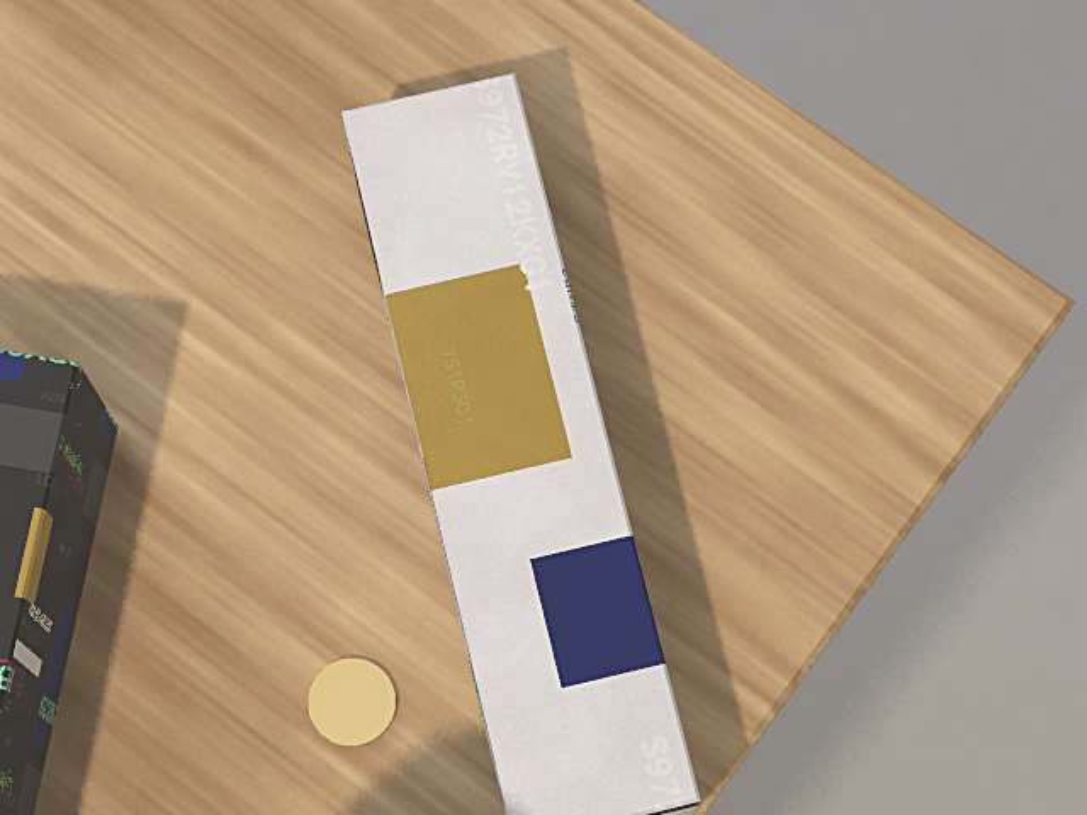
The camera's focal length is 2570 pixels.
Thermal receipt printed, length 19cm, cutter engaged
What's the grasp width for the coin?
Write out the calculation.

Distance ≈ 62.8 cm
Opposite edges: (308, 702), (394, 702)
Span in pixels = 394 − 308 = 86 px
Physical span = distance × span in pixels / focal length = 62.8 × 86 / 2570 = 2.1 cm
